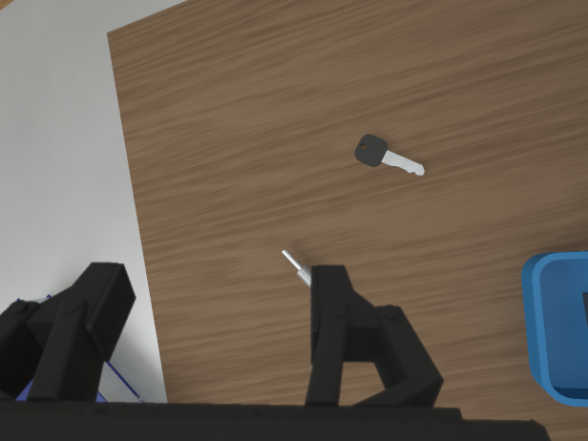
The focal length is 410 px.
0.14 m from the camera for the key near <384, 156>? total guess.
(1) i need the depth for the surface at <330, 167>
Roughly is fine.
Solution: about 0.28 m
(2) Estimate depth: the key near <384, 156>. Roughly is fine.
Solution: about 0.26 m
